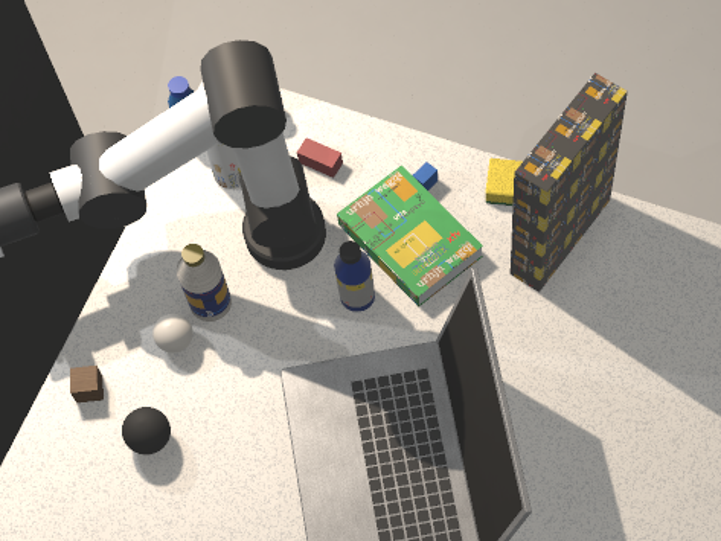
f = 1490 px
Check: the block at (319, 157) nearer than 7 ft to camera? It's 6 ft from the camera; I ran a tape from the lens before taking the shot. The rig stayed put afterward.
Yes
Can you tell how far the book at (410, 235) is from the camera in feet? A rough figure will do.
6 ft
